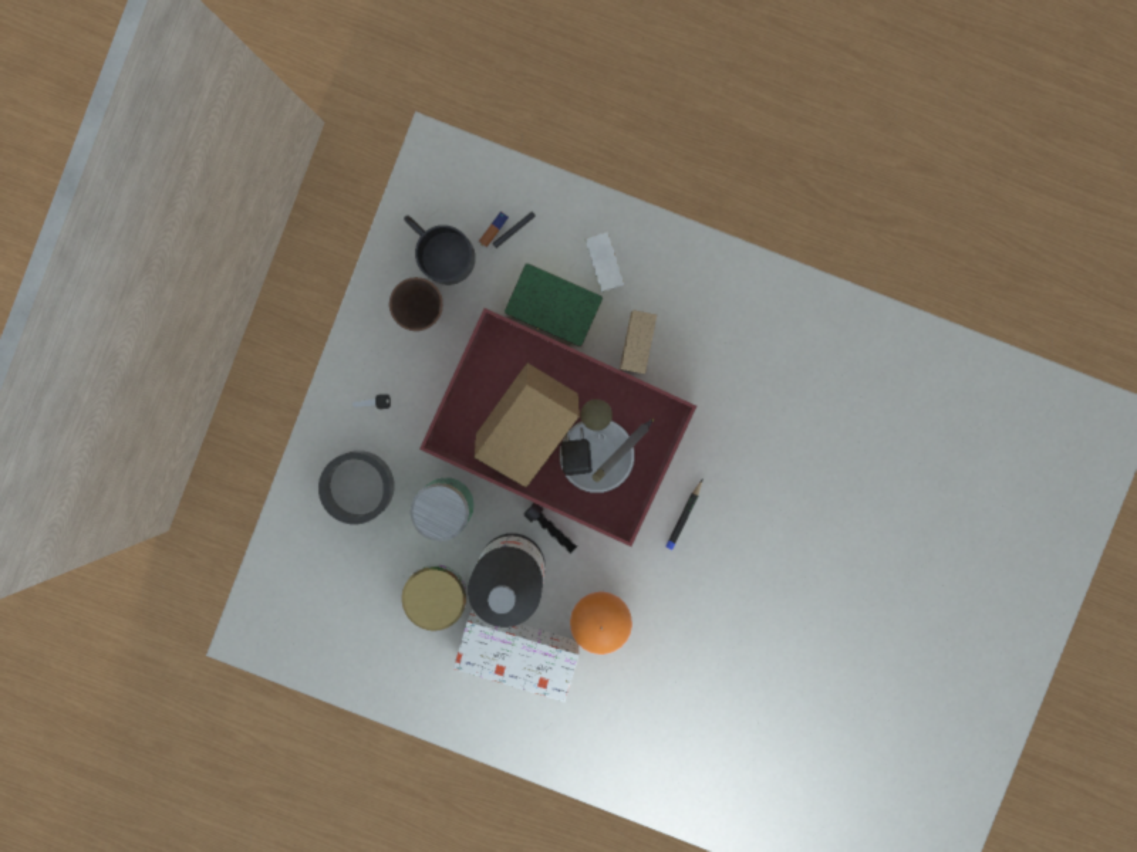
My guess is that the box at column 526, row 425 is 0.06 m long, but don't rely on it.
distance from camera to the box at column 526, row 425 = 1.98 m
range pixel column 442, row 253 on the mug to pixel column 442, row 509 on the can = 0.35 m
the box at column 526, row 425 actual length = 0.14 m
